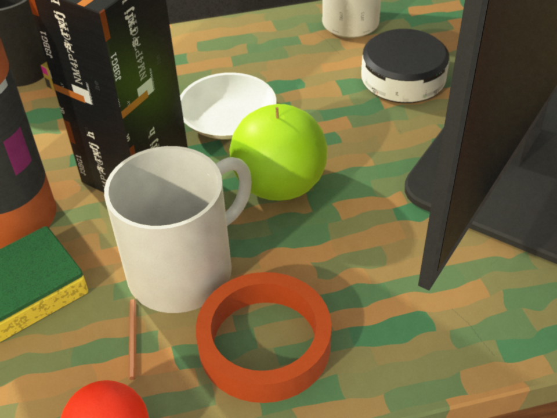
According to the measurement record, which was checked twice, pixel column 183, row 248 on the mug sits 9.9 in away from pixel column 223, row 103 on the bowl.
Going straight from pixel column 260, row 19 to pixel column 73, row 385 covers 18.6 in.
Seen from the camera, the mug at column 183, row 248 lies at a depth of 21.3 in.
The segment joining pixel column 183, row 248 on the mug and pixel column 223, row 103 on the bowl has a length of 9.9 in.
